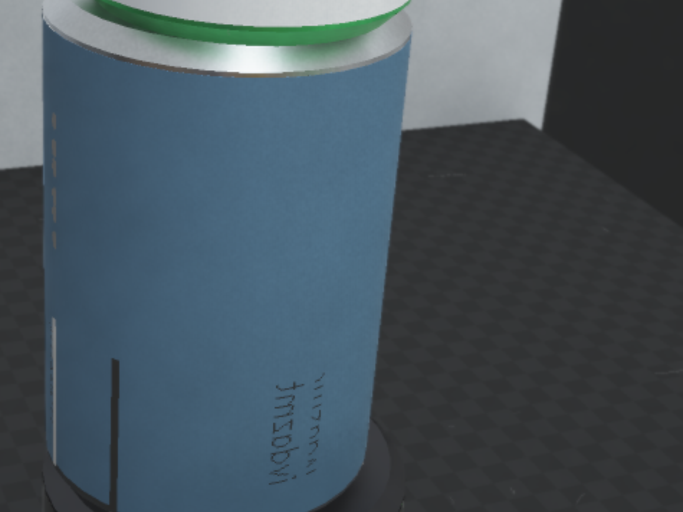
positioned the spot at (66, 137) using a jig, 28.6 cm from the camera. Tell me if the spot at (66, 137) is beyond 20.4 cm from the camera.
Yes.
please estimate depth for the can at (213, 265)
28.3 cm.
